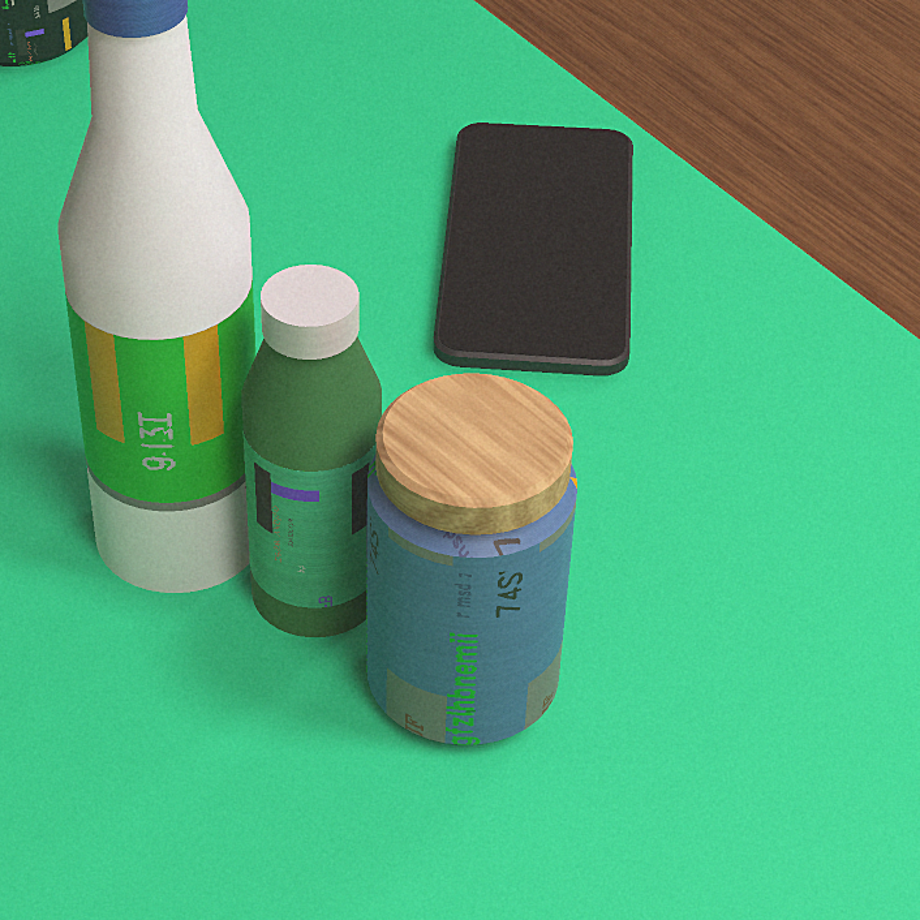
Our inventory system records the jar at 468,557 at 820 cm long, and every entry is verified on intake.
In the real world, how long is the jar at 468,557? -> Roughly 12 cm. The 820 cm figure must have the wrong number or unit.
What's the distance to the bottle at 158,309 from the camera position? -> The camera is 65.4 cm from the bottle at 158,309.
